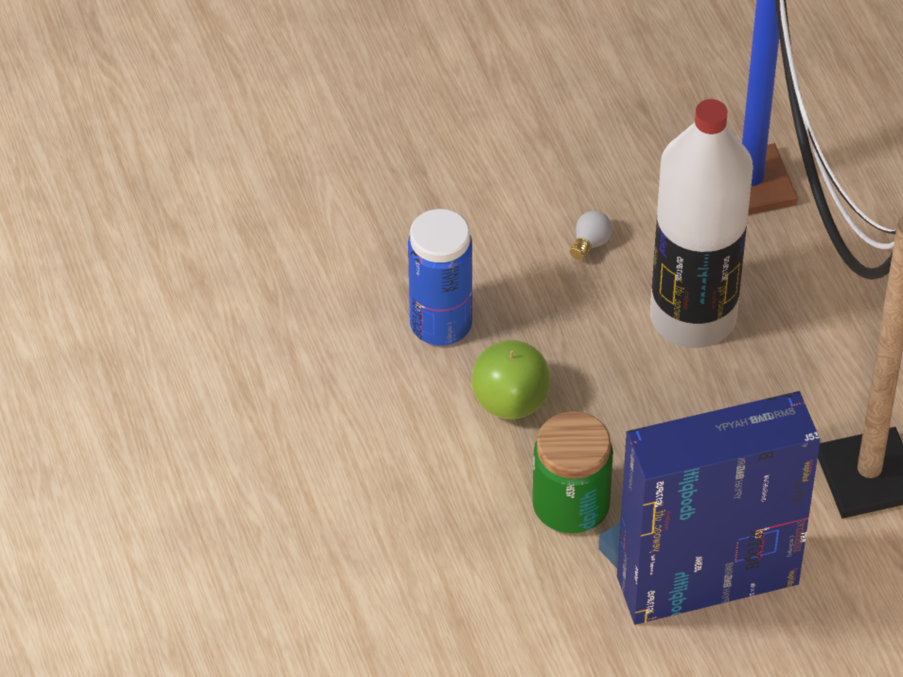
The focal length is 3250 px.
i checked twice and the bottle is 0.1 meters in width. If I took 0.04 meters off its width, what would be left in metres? 0.06 meters.
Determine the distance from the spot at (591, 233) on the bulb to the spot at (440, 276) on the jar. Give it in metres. ~0.25 meters.
